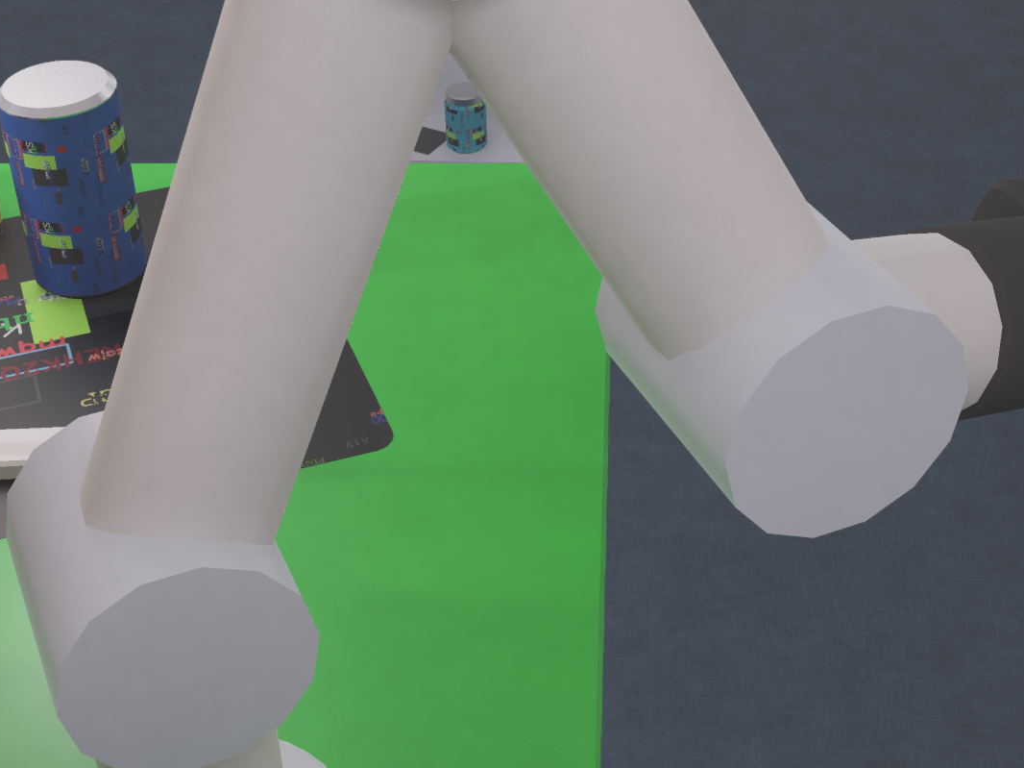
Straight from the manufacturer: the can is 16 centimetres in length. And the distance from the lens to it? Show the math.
Actual span ≈ 16.0 cm (given)
Edges: (50, 62), (97, 296)
Span in the image = √((97 − 50)² + (296 − 62)²) = 239 px
Focal length ≈ 1770 px
Depth = focal length × actual span ÷ span in the image = 1770 × 16.0 ÷ 239 = 118.5 cm
